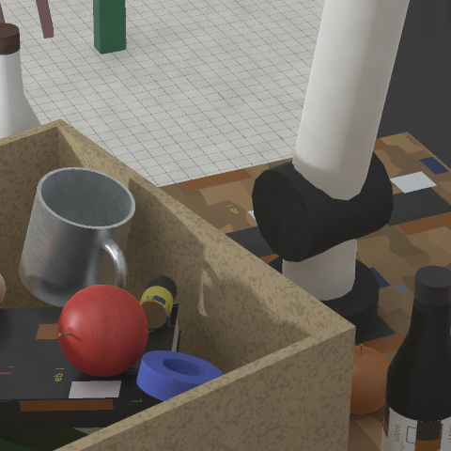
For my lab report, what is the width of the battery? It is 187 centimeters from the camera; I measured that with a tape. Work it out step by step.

Depth = 187.0 cm (from the question)
Edges: (142, 297), (171, 307)
Size in pixels = √((171 − 142)² + (307 − 297)²) = 31 px
Focal length ≈ 1720 px
True size = depth × size in pixels ÷ focal length = 187.0 × 31 ÷ 1720 = 3.4 cm
